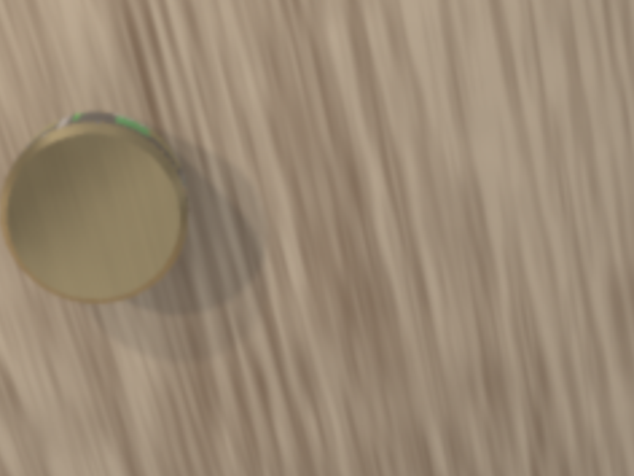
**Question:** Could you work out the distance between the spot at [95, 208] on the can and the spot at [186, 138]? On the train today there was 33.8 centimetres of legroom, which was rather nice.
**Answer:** Around 5.9 centimetres, point to point.

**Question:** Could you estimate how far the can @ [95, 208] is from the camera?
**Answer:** 34.4 centimetres from the camera.

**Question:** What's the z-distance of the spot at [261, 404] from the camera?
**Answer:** That's 43 centimetres.

